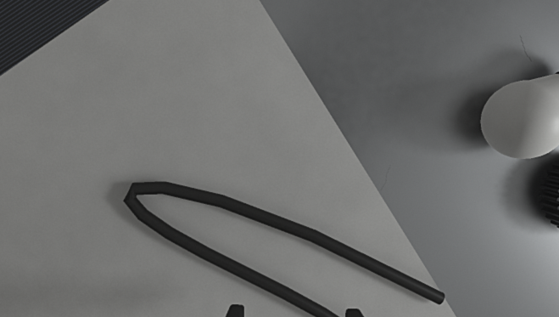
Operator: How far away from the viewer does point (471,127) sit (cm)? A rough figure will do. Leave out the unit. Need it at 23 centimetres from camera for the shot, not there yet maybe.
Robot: 19
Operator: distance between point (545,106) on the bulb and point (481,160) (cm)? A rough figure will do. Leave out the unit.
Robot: 4
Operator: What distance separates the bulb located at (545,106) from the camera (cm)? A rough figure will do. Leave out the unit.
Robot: 16
